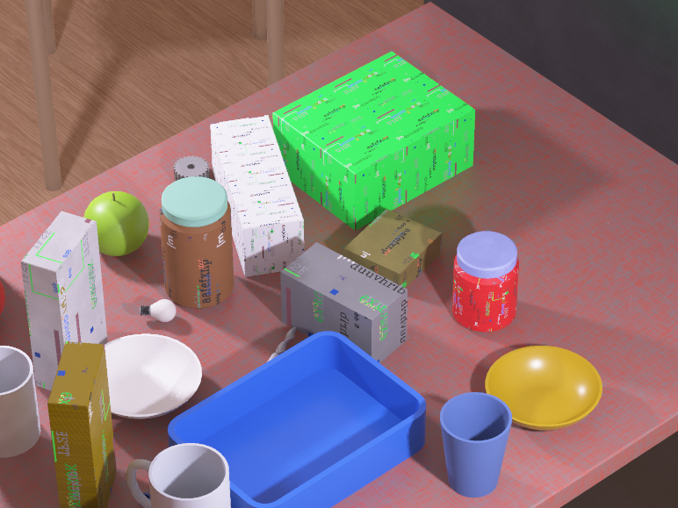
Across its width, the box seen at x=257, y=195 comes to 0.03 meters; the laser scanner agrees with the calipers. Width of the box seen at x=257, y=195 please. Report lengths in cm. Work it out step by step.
Actual size: about 3.0 cm (from the question)
So the width is 3.0 cm.
